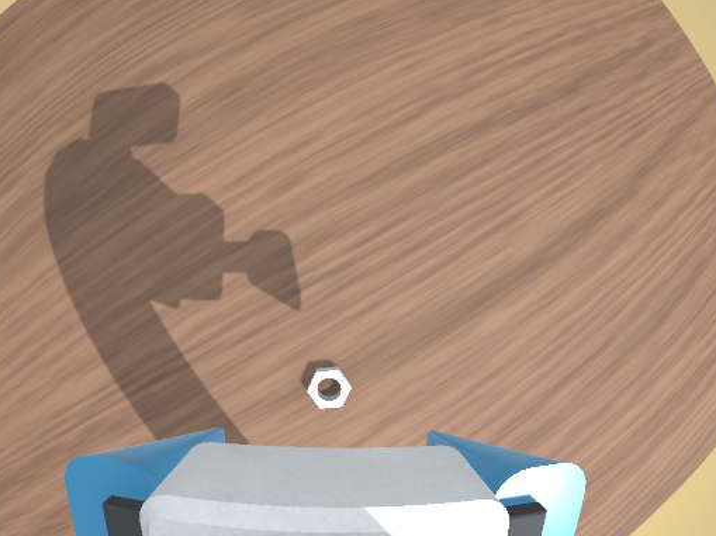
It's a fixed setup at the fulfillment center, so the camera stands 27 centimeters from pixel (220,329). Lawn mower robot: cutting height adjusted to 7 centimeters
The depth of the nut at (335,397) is 26.6 centimeters.
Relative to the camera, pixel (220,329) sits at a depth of 27 centimeters.
